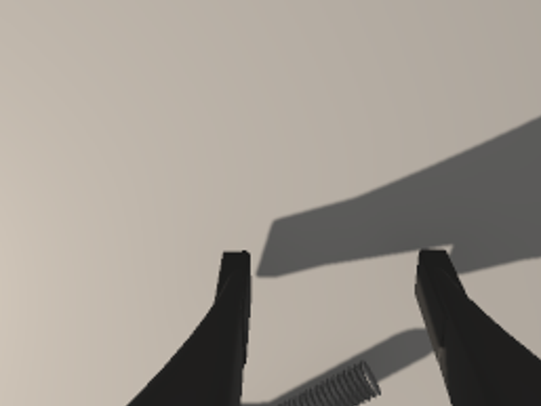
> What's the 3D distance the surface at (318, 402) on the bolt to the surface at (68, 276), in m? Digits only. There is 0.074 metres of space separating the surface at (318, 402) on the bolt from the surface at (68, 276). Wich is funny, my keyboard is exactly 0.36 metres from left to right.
0.074
